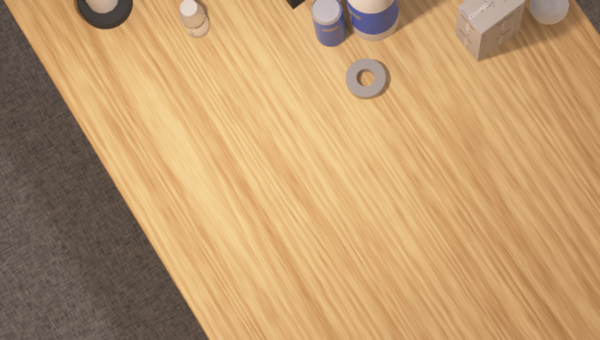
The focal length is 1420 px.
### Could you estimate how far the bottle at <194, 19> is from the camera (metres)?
2.44 meters

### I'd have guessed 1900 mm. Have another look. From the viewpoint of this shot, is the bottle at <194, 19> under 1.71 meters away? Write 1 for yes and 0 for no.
0

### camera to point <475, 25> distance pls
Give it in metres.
2.33 meters

